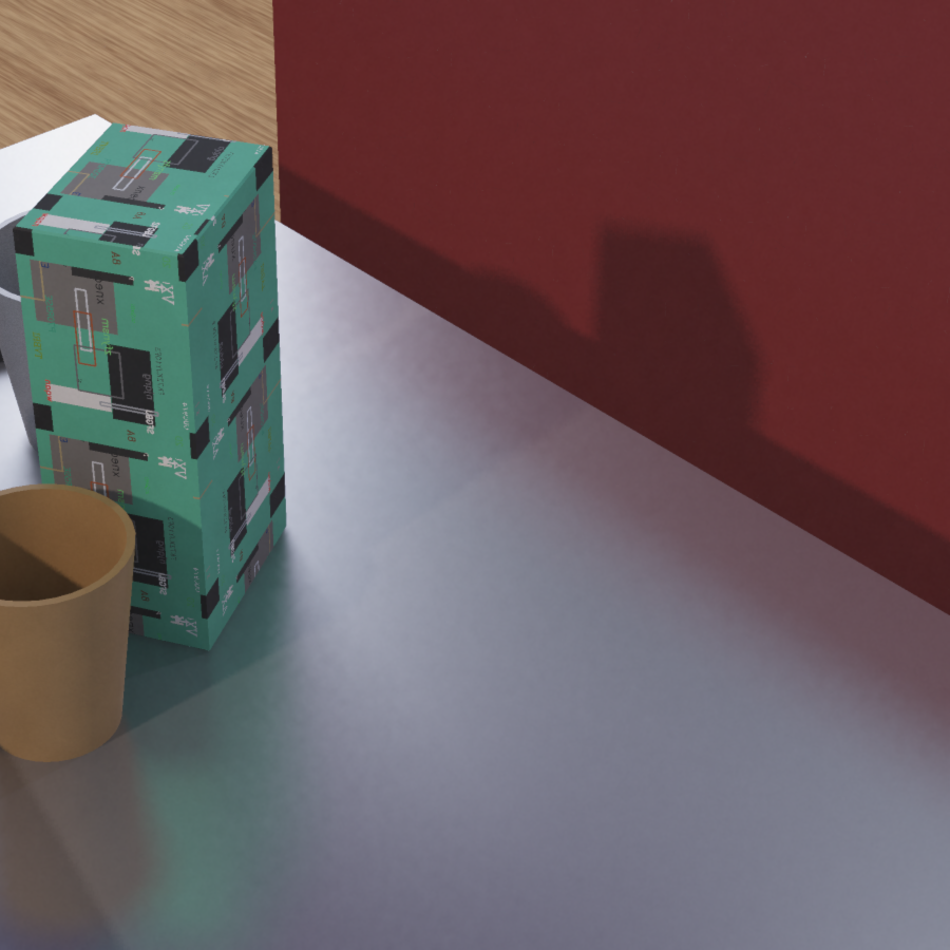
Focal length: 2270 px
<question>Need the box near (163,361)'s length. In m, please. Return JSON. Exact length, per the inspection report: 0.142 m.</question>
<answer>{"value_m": 0.142}</answer>
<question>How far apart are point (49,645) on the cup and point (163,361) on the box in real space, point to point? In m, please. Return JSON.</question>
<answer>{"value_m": 0.078}</answer>
